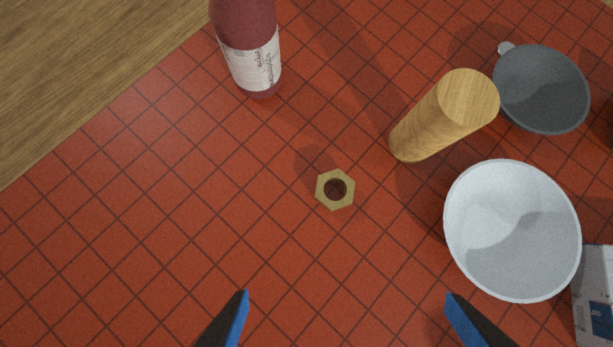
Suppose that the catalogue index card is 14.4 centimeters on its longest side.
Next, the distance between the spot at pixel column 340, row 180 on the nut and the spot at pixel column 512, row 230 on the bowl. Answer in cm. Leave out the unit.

16.1

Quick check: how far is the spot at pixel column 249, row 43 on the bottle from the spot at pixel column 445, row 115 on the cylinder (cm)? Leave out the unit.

13.8

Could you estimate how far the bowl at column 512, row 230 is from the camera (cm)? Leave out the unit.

23.7

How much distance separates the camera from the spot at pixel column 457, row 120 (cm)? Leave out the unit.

16.4

